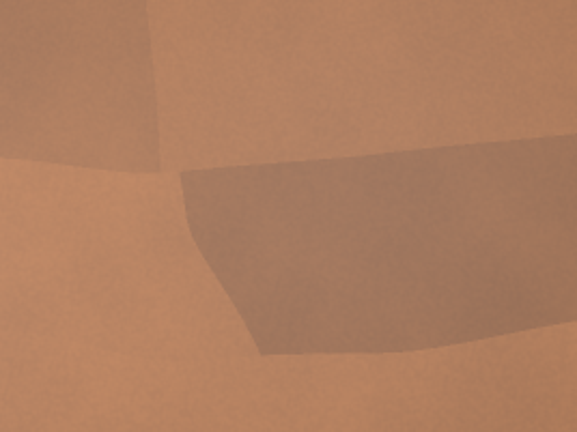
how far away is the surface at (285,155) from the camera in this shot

15.4 centimeters.

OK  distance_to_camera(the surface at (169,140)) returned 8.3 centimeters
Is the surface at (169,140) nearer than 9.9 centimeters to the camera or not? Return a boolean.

True

